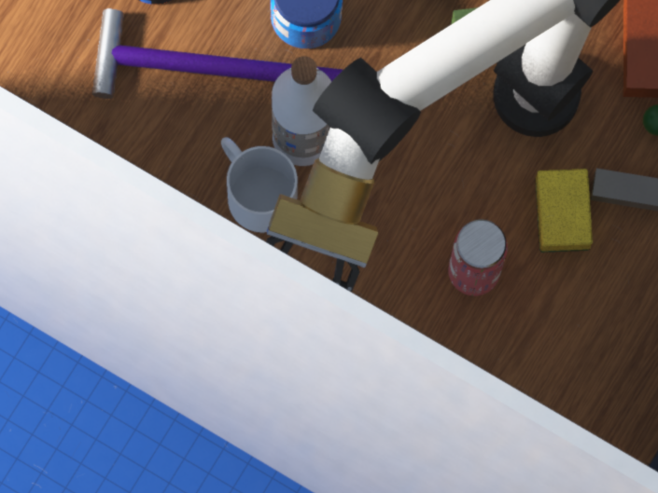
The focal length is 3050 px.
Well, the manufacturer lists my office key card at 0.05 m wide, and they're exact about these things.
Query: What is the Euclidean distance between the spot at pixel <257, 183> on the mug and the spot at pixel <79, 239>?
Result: 0.25 m
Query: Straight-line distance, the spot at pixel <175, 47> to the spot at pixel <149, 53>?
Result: 0.04 m
